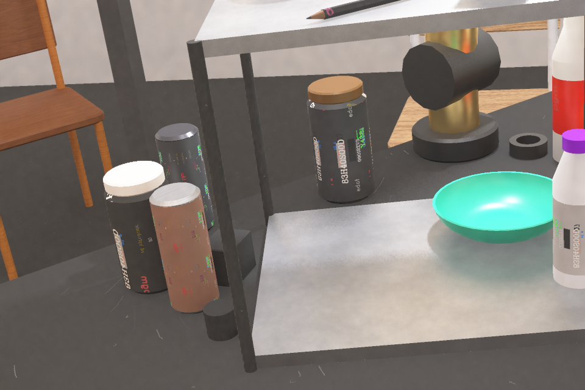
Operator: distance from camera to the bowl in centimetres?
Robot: 108.4 cm
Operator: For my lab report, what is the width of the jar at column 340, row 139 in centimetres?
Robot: 7.3 cm
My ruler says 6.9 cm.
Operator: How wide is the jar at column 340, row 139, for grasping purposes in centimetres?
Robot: 6.9 cm
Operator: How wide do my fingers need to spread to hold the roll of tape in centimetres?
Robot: 4.6 cm
